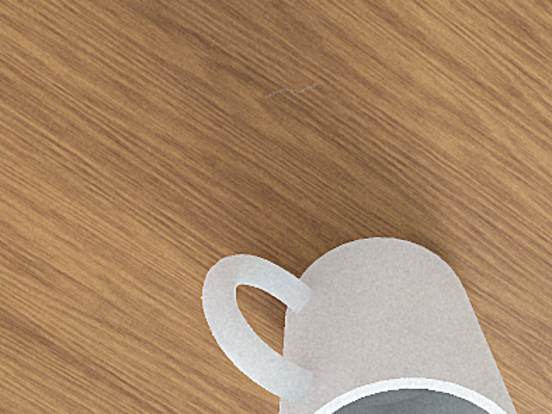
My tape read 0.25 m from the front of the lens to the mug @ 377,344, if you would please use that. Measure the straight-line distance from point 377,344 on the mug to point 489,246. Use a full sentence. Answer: As the crow flies, point 377,344 on the mug to point 489,246 is 0.102 m.
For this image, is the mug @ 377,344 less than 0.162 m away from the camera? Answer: No.
